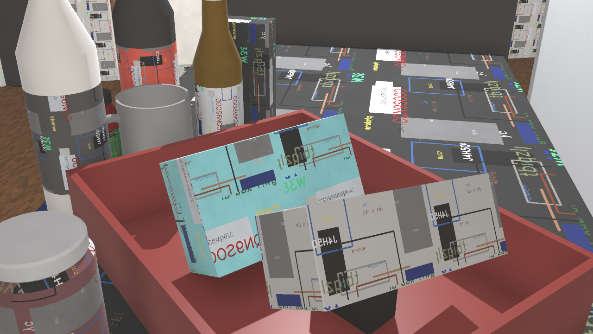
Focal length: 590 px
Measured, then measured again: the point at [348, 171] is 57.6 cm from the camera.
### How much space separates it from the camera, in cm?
57.6 cm

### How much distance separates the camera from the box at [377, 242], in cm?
approx. 39.4 cm

